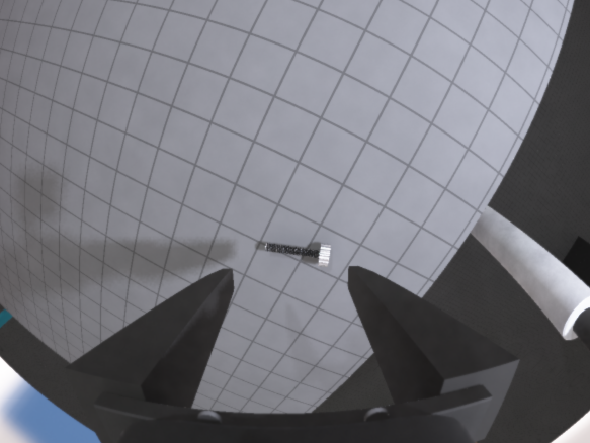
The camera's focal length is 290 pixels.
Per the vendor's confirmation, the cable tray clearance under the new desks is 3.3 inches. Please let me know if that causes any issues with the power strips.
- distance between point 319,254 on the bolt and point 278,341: 5.9 inches
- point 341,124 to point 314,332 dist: 9.7 inches
